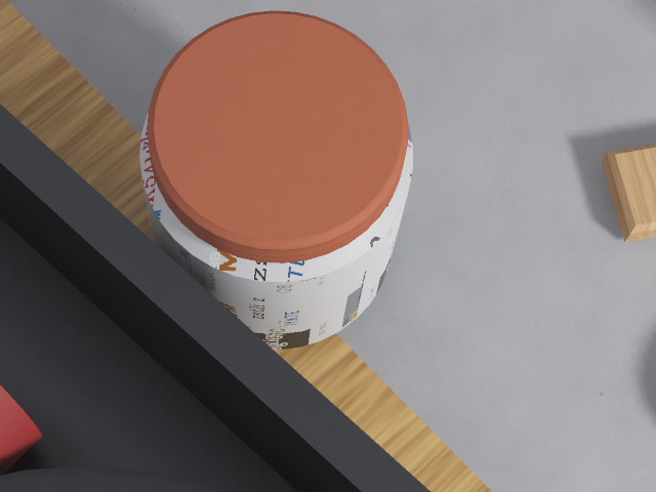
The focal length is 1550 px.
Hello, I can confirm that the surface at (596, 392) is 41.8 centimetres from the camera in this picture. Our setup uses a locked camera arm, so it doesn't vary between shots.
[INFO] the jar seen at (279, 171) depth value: 35 centimetres
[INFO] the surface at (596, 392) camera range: 41.8 centimetres
